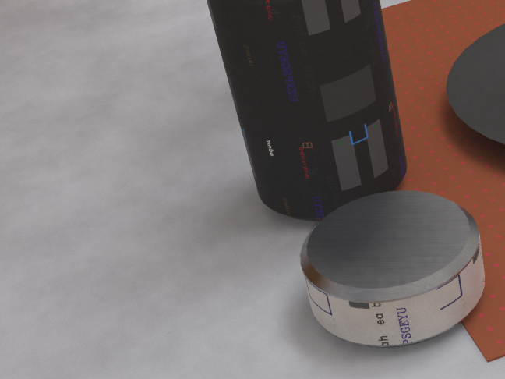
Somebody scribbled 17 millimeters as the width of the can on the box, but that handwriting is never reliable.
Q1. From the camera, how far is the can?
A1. 506 millimeters.

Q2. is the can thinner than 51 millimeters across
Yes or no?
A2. No.

